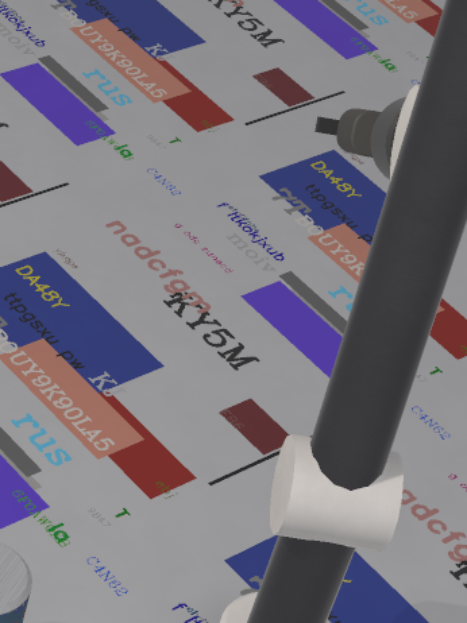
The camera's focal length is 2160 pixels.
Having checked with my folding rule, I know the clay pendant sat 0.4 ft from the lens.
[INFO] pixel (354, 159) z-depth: 7.3 ft
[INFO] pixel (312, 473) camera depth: 4.9 ft
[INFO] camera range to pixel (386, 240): 4.7 ft
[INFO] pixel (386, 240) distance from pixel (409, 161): 0.2 ft
